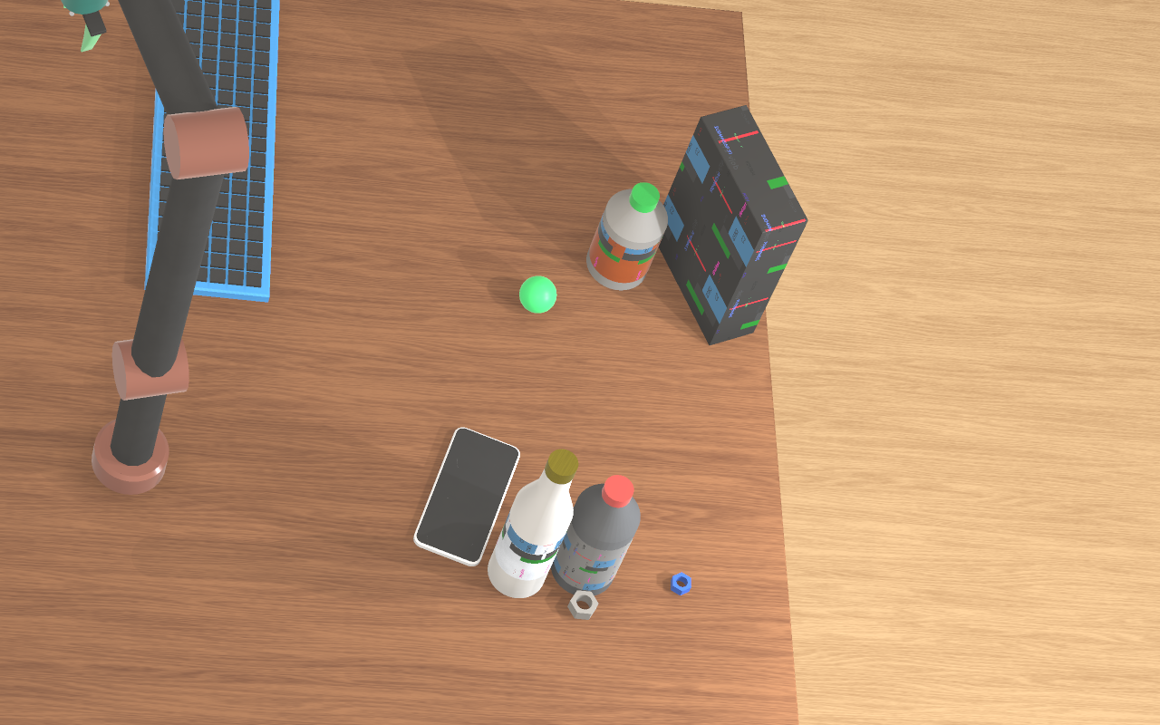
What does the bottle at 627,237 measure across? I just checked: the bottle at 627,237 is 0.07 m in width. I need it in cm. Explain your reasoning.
Real size: about 7.0 cm (from the question)
Answer: 7.0 cm
